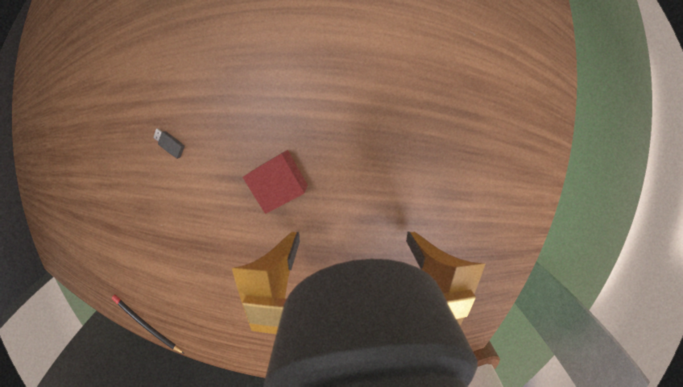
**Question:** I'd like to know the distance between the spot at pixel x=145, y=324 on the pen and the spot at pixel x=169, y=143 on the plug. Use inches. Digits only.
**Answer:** 9.9

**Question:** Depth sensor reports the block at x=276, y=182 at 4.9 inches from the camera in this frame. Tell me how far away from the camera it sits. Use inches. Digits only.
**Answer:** 4.9

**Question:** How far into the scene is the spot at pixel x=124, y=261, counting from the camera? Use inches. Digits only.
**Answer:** 6.4

